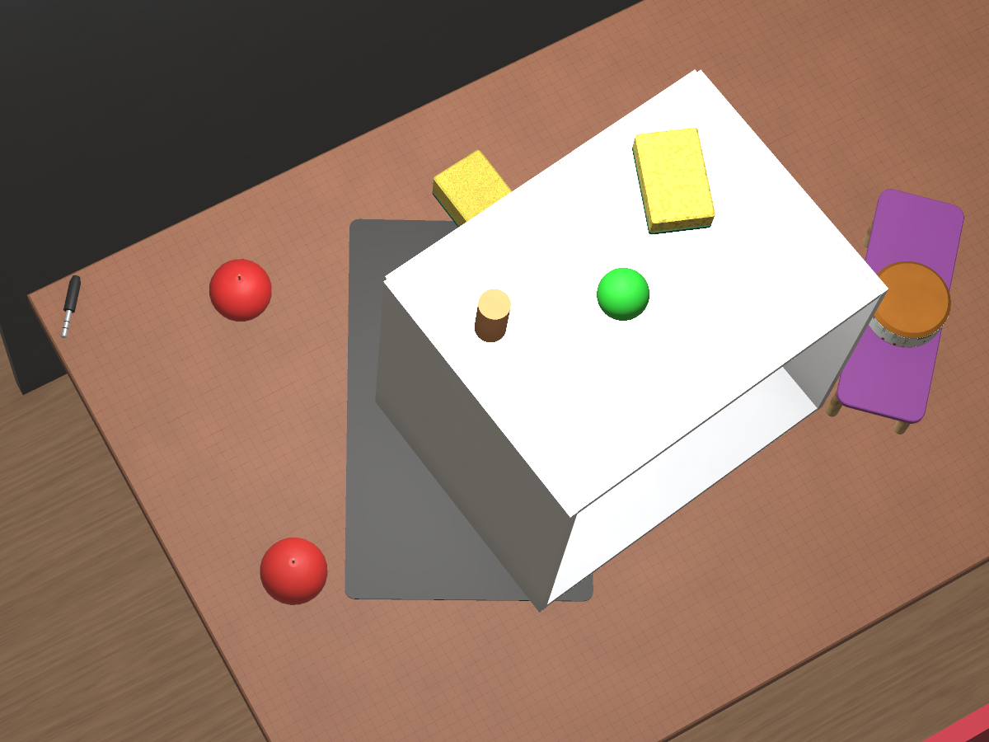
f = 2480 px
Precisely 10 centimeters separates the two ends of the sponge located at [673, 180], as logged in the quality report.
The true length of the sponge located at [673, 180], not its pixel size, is 10 centimeters.
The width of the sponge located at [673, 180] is 7 centimeters.
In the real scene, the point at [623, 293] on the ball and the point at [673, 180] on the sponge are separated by 14 centimeters, point to point.
